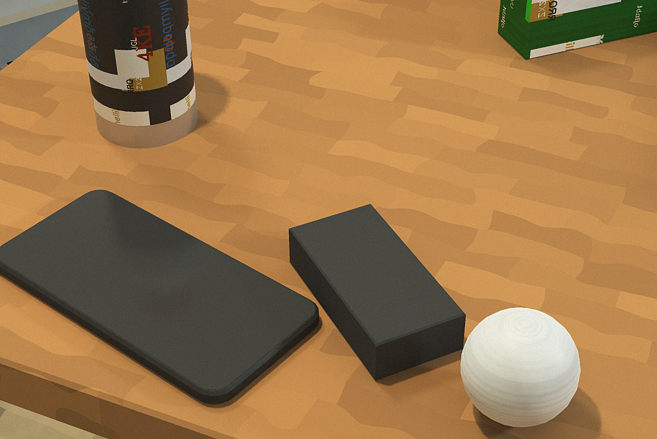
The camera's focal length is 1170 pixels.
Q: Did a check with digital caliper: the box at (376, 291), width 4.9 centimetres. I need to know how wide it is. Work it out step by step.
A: Actual size = 4.9 cm (your figure)
Answer: 4.9 cm
